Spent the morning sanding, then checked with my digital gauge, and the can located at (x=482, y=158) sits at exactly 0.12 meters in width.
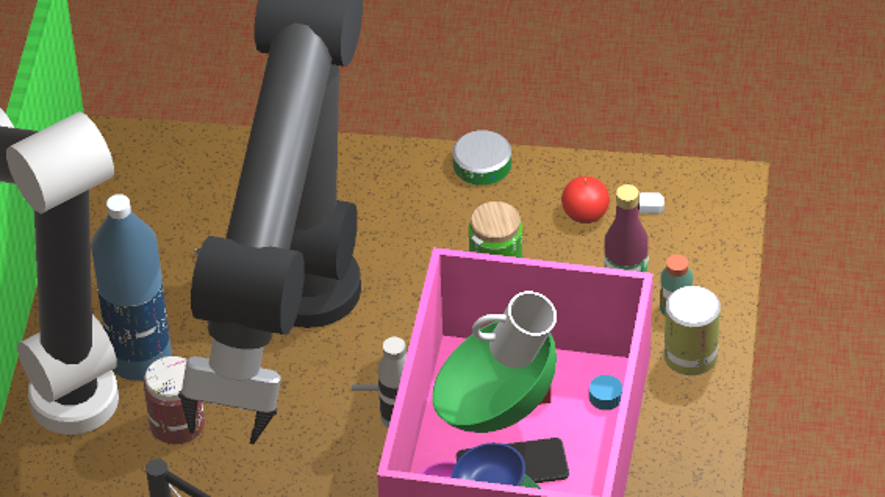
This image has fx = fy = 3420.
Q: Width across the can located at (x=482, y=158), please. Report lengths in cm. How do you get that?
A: Physical span ≈ 12.0 cm (from the question)
Answer: 12.0 cm
